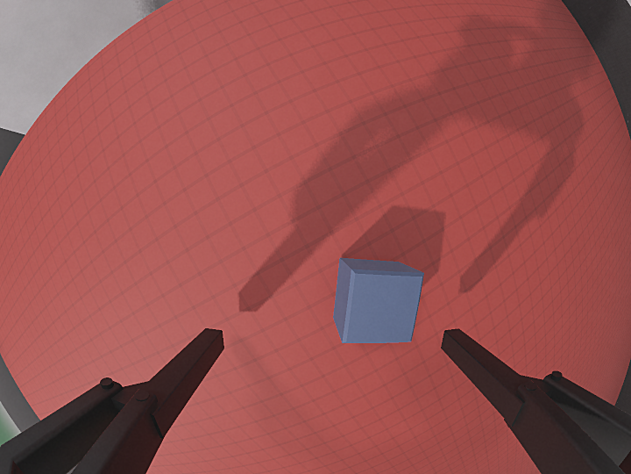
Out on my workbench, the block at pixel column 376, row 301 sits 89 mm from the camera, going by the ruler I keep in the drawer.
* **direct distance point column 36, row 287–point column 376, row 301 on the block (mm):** 235
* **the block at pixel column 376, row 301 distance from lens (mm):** 89
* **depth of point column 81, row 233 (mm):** 106
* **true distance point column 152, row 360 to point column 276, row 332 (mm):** 80
